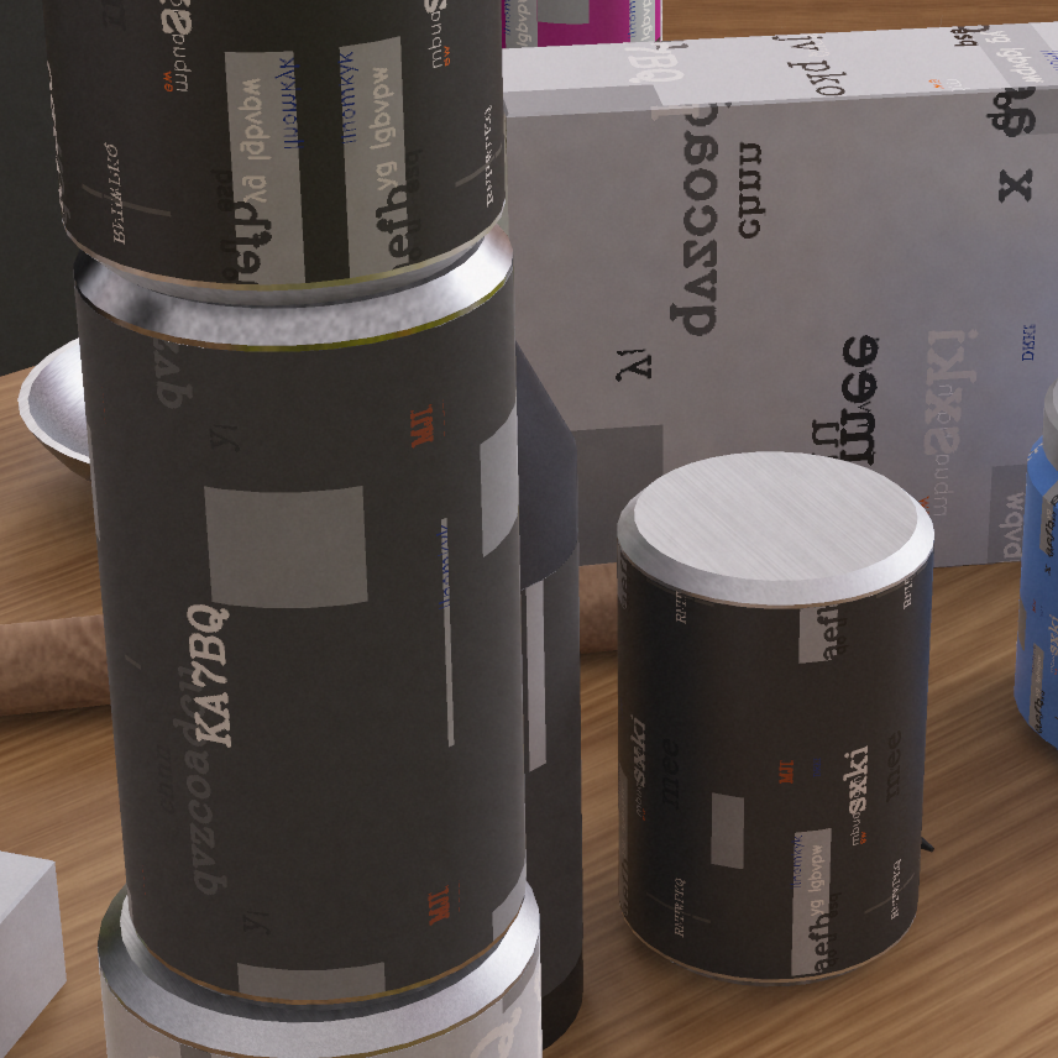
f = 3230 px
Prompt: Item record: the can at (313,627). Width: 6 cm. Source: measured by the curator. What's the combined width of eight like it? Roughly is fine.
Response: 48 cm

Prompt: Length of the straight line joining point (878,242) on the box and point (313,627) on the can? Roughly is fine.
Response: 42 cm

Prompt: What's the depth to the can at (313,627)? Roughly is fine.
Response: 45 cm

